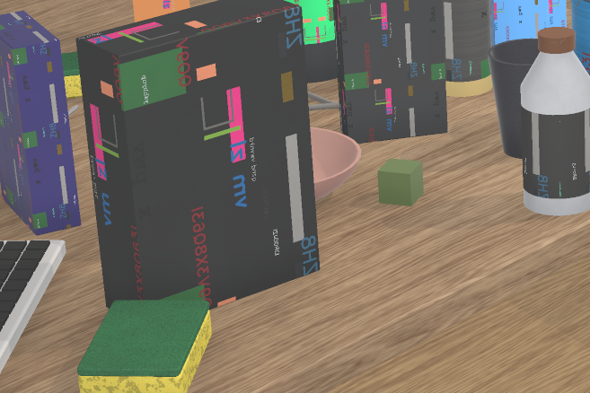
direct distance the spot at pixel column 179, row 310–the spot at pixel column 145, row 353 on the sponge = 0.07 m
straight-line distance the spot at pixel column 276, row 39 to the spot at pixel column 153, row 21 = 0.09 m
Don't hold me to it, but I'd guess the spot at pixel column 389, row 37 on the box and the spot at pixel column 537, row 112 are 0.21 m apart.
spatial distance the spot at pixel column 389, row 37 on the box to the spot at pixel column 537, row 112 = 0.22 m
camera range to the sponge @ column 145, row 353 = 1.48 m
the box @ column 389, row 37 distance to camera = 1.87 m
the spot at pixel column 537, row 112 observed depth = 1.7 m
